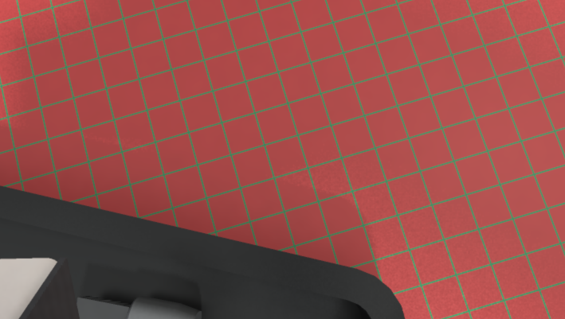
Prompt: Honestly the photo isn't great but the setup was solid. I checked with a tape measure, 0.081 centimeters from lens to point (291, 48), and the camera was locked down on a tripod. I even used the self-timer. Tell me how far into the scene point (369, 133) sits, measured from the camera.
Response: 16.8 centimeters.

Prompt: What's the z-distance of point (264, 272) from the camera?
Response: 13.3 centimeters.

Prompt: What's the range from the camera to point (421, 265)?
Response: 16 centimeters.

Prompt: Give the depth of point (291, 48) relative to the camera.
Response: Roughly 17.4 centimeters. The 0.081 centimeters figure must have the wrong number or unit.

